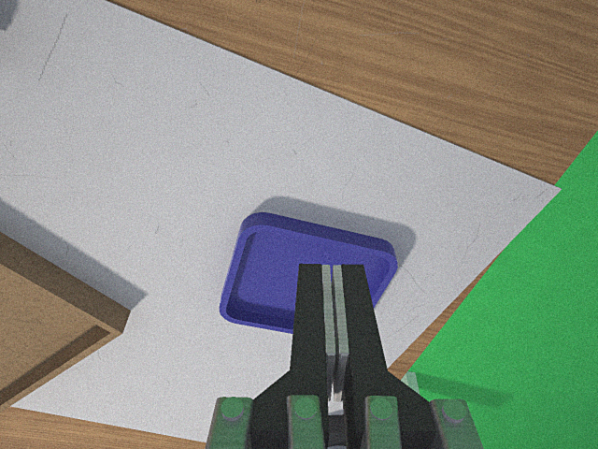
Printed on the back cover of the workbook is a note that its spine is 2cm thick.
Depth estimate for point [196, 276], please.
~30.9cm
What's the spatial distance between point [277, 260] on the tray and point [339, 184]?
~6.9cm
